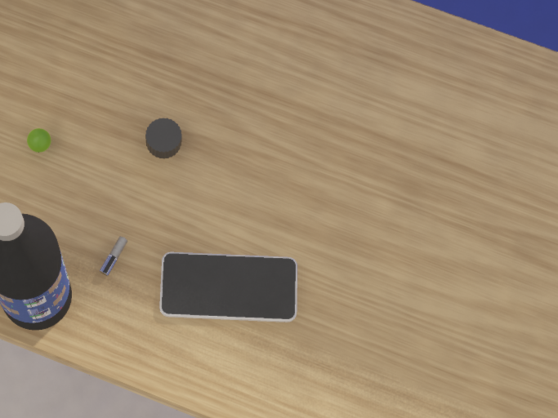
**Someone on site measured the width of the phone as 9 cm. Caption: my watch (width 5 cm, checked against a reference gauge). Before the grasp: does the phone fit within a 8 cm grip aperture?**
no

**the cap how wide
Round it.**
5 cm

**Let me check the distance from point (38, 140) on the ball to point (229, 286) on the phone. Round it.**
34 cm

